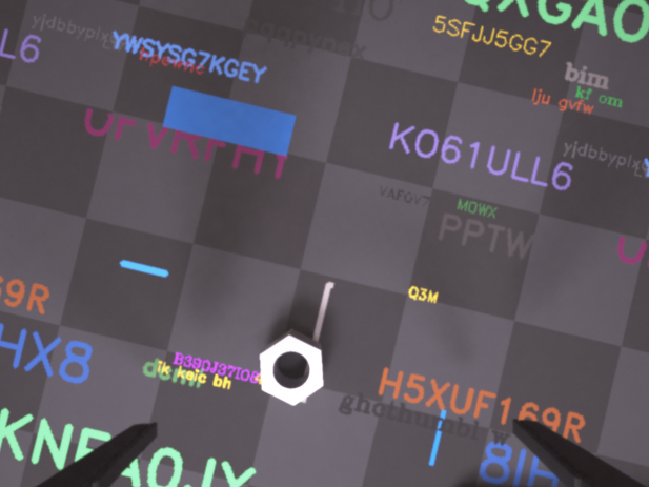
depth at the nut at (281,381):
126 millimeters
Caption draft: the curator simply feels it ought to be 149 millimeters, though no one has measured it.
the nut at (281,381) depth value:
126 millimeters
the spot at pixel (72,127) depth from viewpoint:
134 millimeters
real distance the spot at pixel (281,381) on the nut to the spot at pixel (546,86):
136 millimeters
